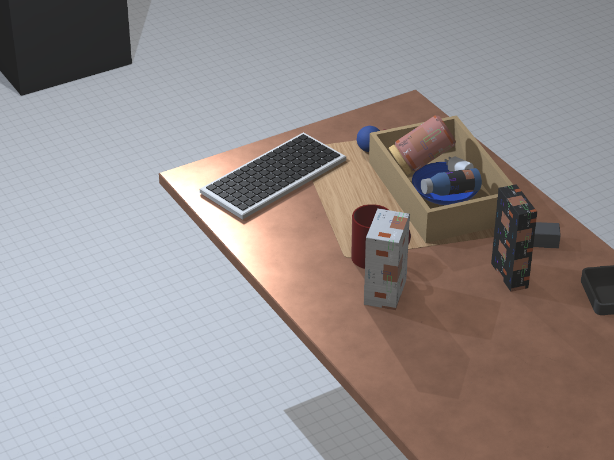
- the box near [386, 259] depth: 2.76 m
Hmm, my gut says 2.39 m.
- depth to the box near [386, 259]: 2.76 m
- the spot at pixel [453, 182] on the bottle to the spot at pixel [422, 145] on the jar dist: 0.11 m
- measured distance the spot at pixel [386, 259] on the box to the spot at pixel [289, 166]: 0.49 m
